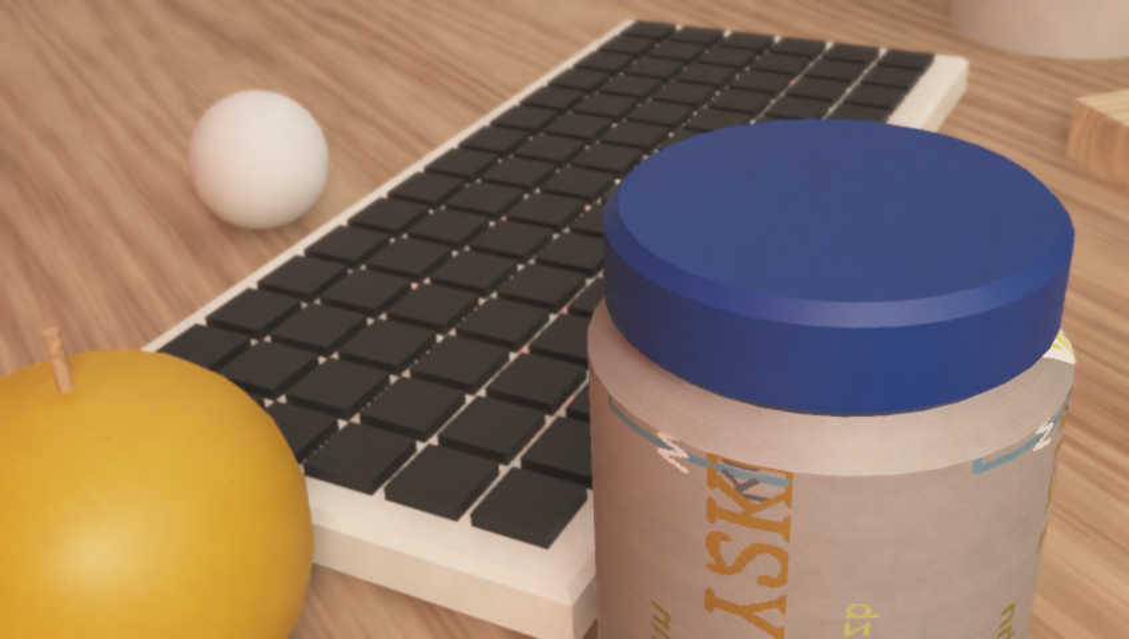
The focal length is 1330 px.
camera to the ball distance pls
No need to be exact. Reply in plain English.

Looks like 37 cm.

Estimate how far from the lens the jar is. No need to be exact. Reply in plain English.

15 cm from the camera.

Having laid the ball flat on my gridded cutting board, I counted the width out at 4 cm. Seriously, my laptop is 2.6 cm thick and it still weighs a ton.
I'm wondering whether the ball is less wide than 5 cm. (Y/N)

Y

